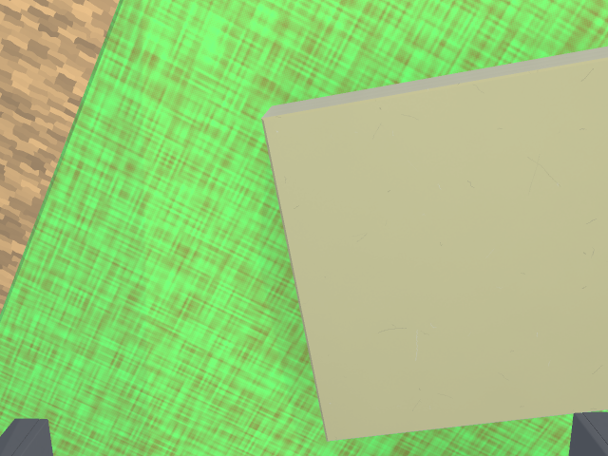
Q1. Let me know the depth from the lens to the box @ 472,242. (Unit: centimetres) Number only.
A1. 21

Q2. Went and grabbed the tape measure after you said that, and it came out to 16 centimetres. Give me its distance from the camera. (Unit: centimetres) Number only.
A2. 16

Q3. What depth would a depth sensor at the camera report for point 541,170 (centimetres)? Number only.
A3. 15

